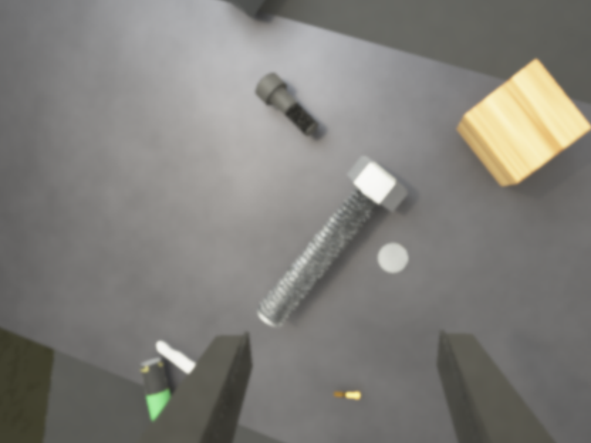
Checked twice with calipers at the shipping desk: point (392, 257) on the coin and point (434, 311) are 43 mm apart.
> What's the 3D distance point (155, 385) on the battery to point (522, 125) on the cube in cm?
27.9 cm
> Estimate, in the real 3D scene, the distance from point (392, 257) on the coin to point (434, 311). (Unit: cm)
4.3 cm
